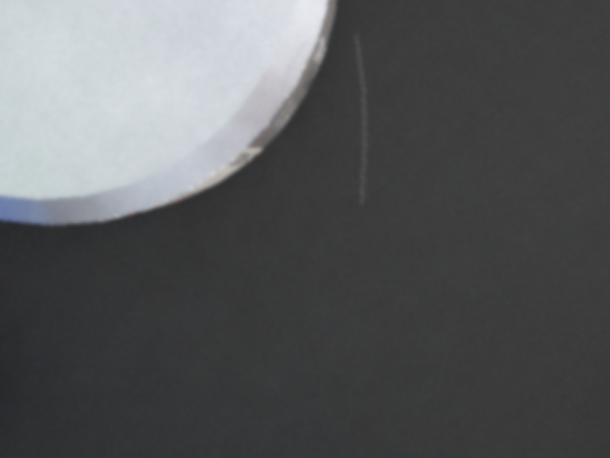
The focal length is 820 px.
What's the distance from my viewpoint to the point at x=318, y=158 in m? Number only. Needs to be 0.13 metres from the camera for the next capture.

0.154

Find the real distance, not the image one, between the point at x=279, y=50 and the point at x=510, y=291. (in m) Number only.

0.067

